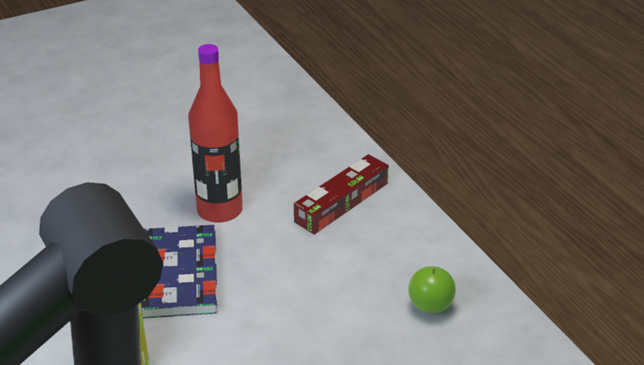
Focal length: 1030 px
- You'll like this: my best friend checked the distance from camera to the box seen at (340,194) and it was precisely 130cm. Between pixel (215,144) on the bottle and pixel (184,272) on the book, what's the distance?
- about 15.7cm
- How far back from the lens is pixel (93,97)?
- about 153.3cm
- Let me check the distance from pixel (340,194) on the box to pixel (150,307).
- about 28.6cm
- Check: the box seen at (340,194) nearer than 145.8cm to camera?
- yes
